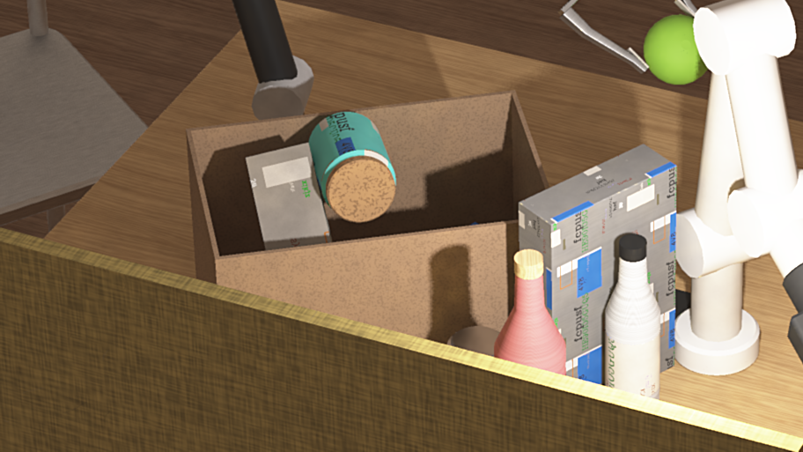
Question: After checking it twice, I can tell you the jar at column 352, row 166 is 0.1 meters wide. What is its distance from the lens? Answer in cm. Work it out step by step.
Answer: Physical span ~ 10.0 cm (given)
Edges: (317, 179), (387, 154)
Span in pixels = sqrt((387 - 317)**2 + (179 - 154)**2) = 74 px
Focal length ~ 3980 px
Depth = focal length * physical span / span in pixels = 3980 * 10.0 / 74 = 537.8 cm
